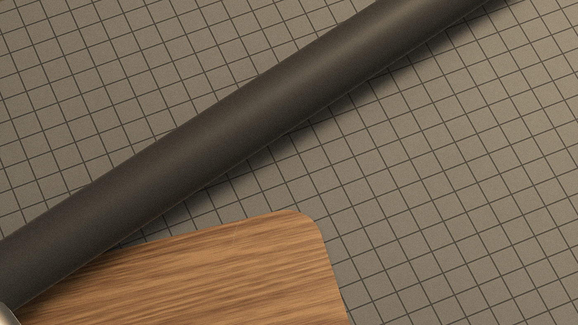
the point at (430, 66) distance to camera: 68.2 cm.
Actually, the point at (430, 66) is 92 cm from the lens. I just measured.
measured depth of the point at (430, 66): 92 cm.
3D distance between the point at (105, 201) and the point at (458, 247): 18.5 cm.
